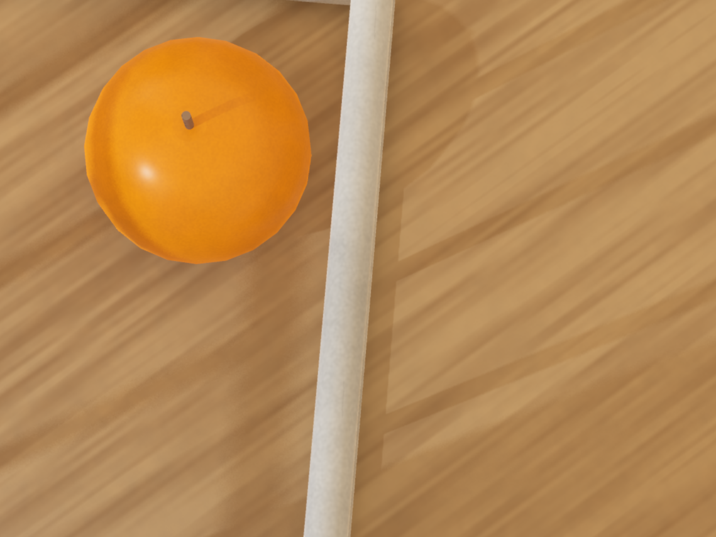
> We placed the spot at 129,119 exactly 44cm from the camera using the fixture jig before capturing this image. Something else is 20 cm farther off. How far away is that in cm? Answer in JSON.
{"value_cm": 64}
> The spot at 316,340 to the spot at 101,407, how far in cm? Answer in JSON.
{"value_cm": 6}
